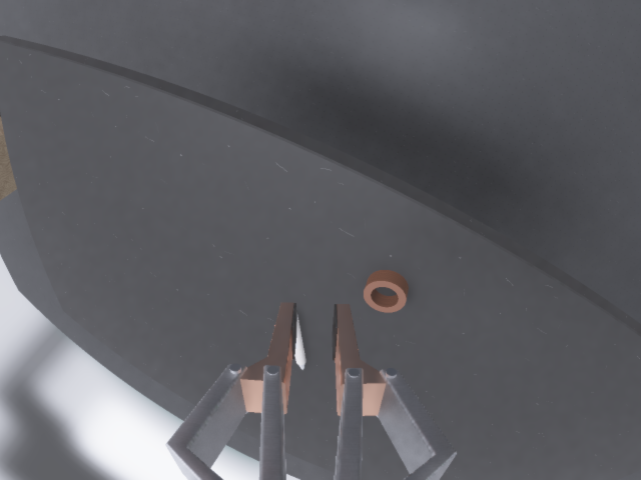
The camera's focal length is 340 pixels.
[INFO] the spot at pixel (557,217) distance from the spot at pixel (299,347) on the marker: 0.947 meters
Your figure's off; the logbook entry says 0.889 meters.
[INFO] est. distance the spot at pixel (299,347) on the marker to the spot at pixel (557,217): 0.889 meters
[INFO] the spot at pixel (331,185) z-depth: 0.319 meters
